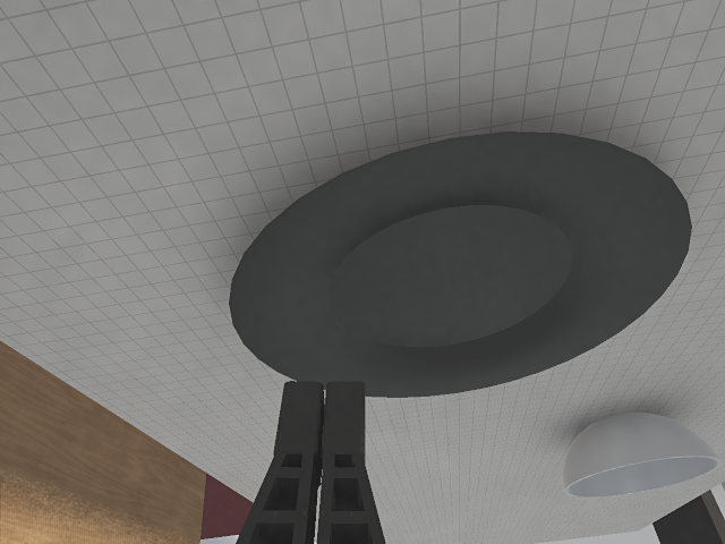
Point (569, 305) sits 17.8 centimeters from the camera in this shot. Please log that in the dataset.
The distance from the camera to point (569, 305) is 17.8 centimeters.
